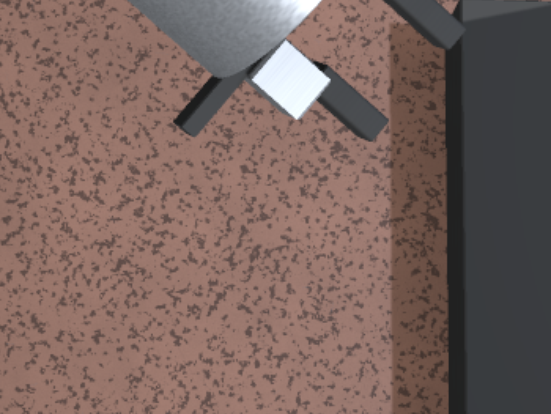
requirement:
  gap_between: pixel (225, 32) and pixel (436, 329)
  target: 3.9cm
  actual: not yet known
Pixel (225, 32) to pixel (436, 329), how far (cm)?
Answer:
Roughly 38.1 cm
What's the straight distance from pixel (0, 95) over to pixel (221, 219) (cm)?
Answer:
Roughly 10.4 cm
